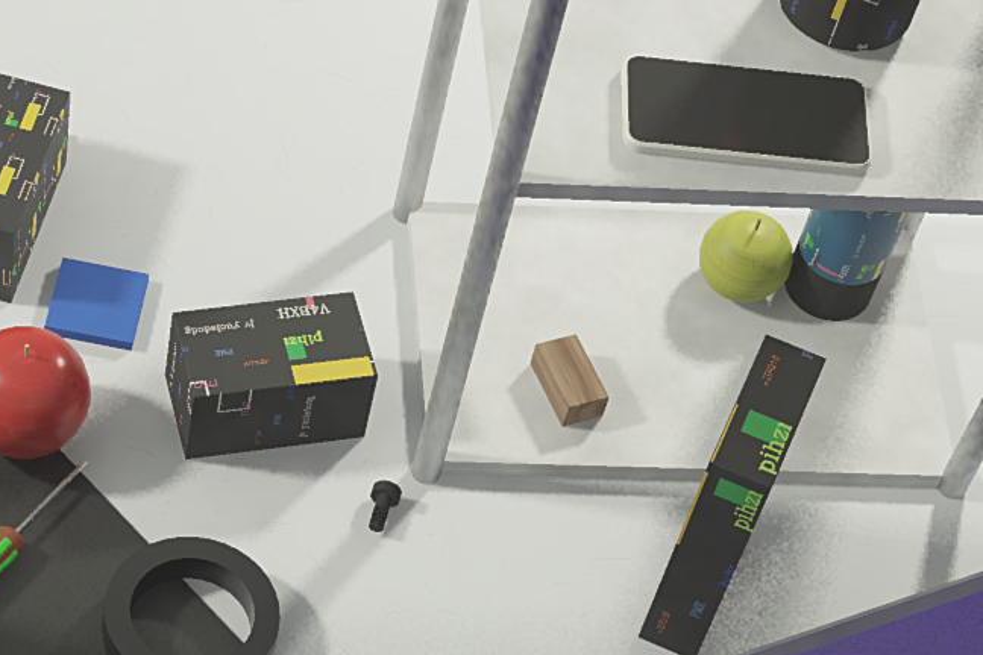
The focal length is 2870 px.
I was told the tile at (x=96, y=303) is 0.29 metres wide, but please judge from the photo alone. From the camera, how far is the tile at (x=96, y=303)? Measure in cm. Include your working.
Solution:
Actual span ≈ 5.8 cm
Endpoints: (53, 295), (140, 312)
Span in pixels = √((140 − 53)² + (312 − 295)²) = 89 px
Distance = focal length × actual span ÷ span in pixels = 2870 × 5.8 ÷ 89 = 187.0 cm
